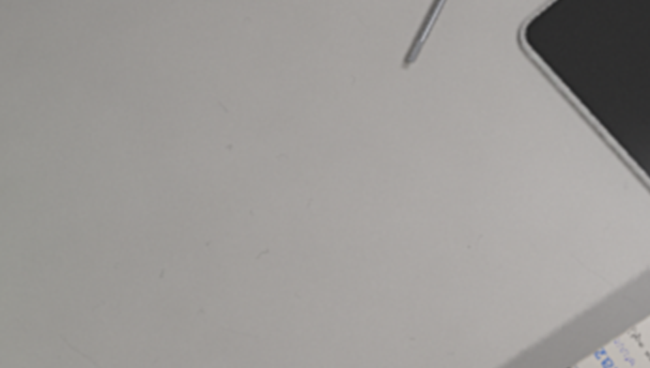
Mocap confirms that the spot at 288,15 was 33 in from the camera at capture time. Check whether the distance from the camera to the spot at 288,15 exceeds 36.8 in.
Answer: no
